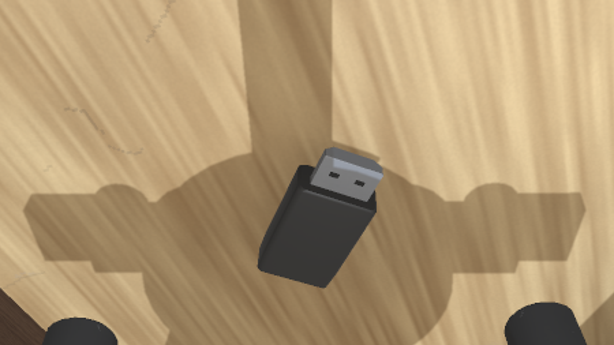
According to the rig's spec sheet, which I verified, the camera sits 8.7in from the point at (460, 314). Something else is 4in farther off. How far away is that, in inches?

12.7in

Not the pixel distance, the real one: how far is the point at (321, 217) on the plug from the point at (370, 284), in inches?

1.9in

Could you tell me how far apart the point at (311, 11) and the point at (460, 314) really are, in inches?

5in

